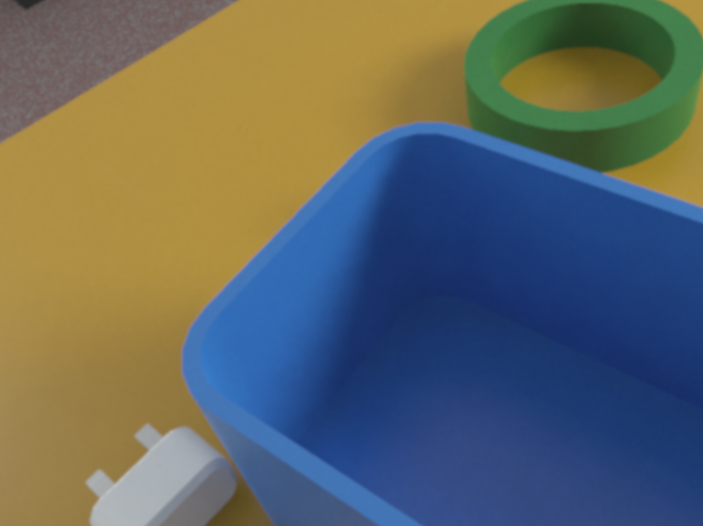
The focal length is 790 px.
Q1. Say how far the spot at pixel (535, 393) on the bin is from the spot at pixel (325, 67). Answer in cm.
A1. roughly 22.1 cm

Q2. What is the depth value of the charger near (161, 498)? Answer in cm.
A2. roughly 24.2 cm

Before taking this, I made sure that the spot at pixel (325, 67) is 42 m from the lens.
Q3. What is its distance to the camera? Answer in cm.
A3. It looks closer to 41.6 cm, so I'd double-check that 42 m.

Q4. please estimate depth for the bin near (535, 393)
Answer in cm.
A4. roughly 26.9 cm

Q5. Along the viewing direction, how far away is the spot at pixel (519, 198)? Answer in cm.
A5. roughly 23.9 cm

